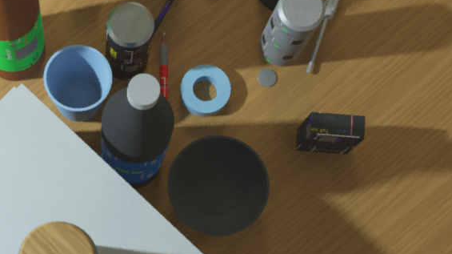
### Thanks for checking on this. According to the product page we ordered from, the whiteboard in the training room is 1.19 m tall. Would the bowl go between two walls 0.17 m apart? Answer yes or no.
Yes.

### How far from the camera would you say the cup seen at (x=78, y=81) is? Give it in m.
Approximately 1.23 m.

